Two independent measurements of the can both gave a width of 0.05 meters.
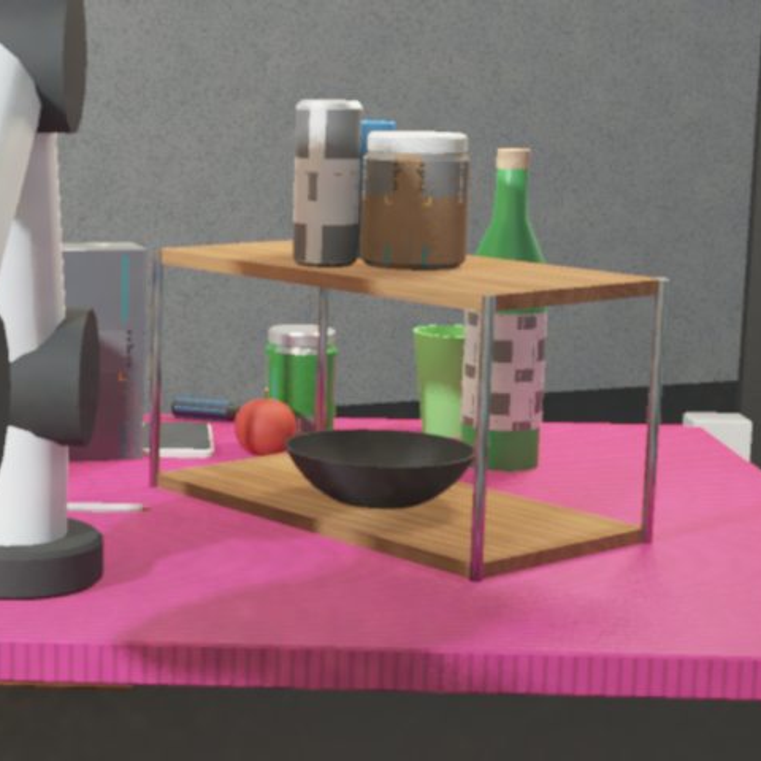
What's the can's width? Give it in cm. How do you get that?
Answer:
Real size ≈ 5.0 cm (from the question)
No estimate is needed, so the answer is 5.0 cm.
